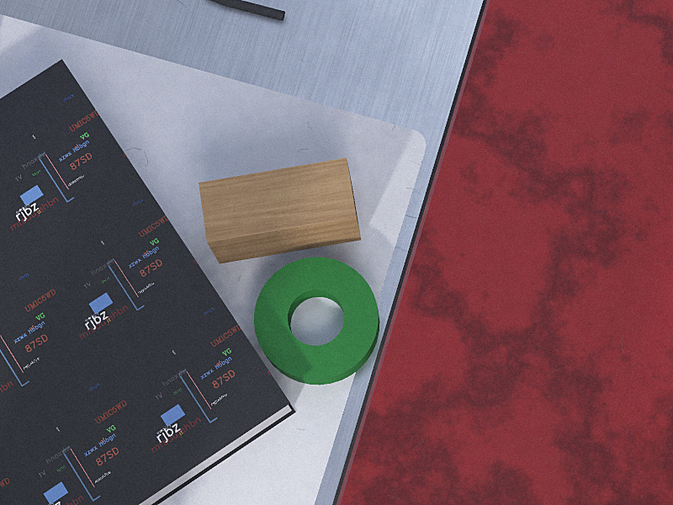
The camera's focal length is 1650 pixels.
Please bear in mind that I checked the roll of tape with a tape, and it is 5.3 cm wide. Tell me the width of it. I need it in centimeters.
According to the information above, 5.3 cm.
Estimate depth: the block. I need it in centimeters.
Depth: 69.3 cm.
